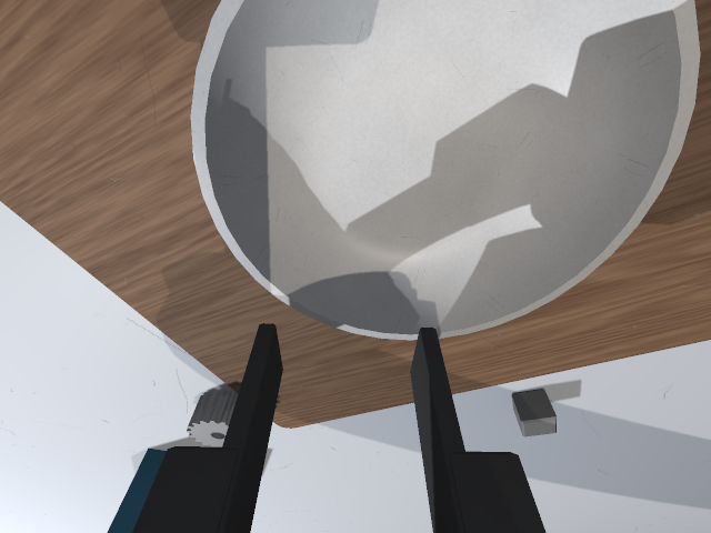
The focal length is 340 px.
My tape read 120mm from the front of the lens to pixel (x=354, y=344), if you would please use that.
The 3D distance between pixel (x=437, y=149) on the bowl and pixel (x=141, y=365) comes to 135mm.
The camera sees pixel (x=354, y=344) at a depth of 120mm.
